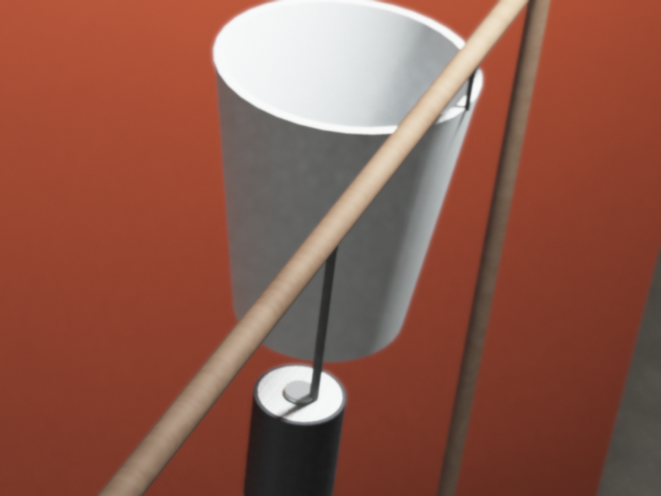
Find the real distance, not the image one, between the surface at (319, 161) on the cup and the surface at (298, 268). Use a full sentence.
The straight-line distance between the surface at (319, 161) on the cup and the surface at (298, 268) is 4.5 inches.
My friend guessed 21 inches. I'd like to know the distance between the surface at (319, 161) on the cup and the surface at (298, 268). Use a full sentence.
In the real scene, the surface at (319, 161) on the cup and the surface at (298, 268) are separated by 4.5 inches, point to point.
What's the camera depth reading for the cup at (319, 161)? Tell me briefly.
The cup at (319, 161) is at a depth of 22.1 inches.
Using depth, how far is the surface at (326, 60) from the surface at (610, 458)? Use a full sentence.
The distance from the surface at (326, 60) to the surface at (610, 458) is 60 inches.
